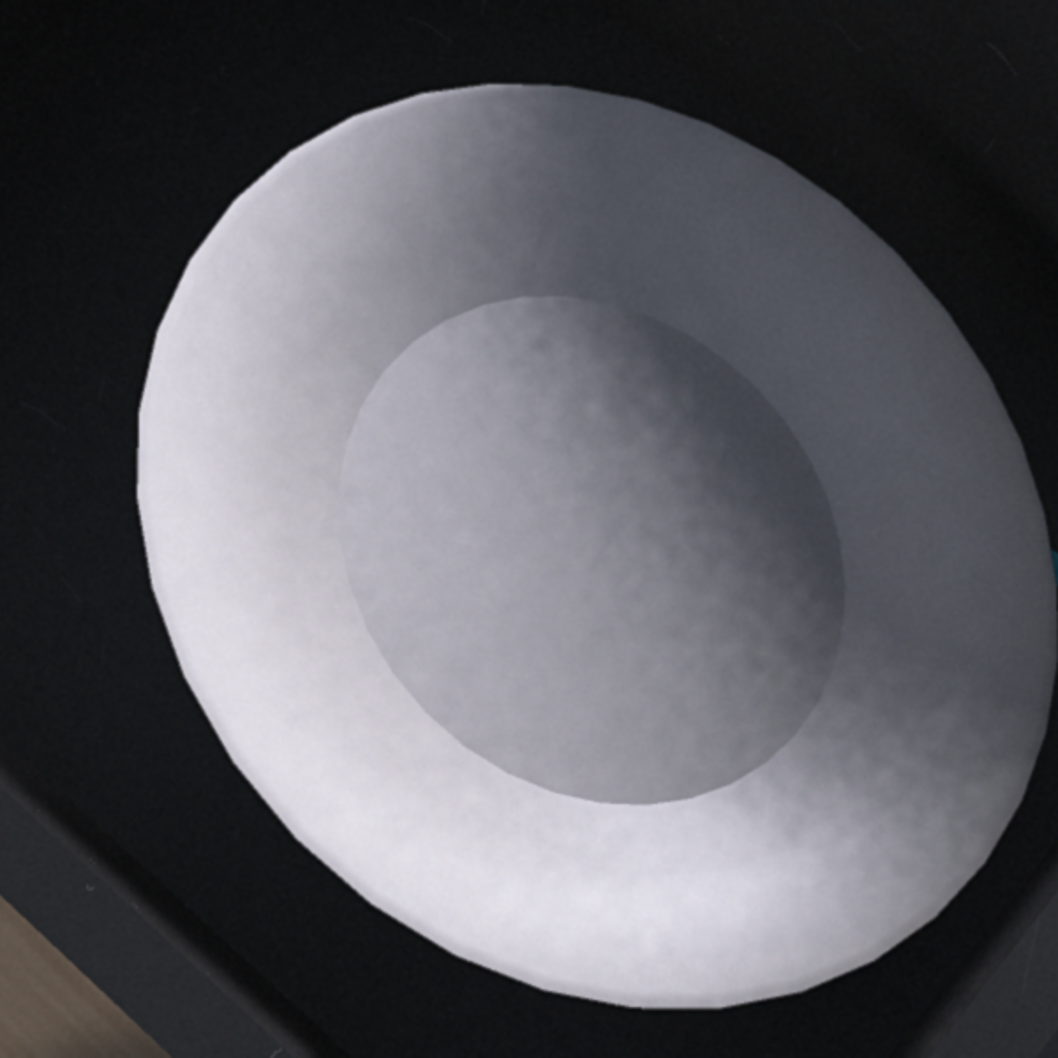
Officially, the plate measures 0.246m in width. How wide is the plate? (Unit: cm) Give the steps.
Physical size = 24.6 cm, as given
Answer: 24.6 cm
